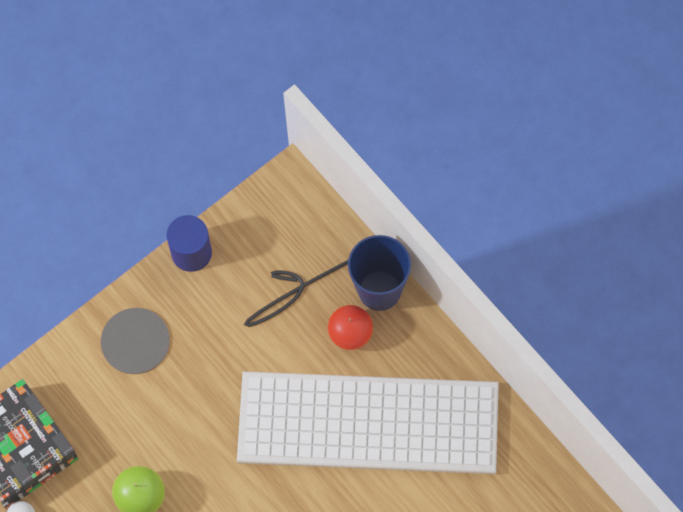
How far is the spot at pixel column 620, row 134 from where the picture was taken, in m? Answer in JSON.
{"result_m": 4.36}

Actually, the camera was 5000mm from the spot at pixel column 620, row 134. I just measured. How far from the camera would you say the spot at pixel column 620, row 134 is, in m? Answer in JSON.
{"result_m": 5}

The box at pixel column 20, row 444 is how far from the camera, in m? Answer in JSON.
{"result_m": 3.73}

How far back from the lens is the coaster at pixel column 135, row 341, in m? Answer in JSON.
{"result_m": 3.84}

